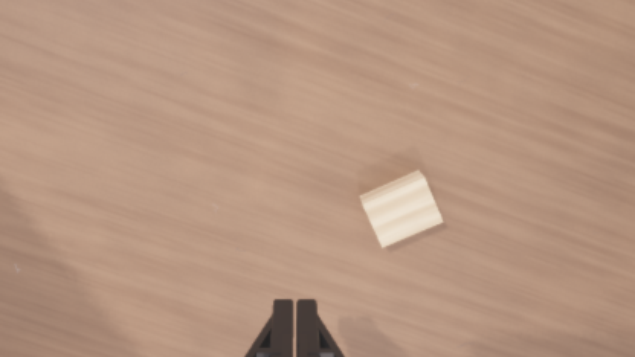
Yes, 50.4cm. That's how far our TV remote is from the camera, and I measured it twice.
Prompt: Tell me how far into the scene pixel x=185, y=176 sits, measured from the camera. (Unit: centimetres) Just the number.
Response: 22.8

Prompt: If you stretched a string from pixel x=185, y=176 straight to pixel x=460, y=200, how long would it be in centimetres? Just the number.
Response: 11.3

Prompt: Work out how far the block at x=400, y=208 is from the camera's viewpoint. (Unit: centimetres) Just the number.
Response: 22.3

